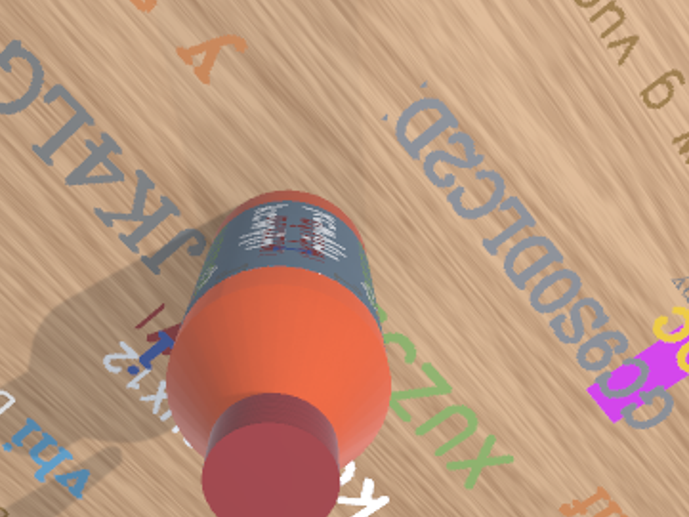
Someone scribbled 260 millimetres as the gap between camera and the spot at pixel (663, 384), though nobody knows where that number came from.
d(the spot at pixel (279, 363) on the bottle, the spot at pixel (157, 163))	128 millimetres
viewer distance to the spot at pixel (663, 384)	322 millimetres
